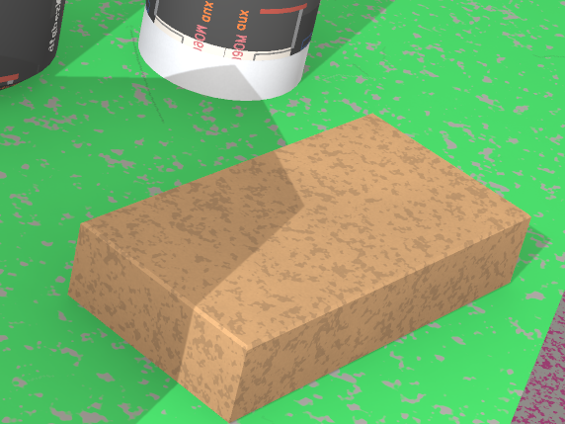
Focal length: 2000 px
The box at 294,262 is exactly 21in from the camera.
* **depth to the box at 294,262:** 21in.
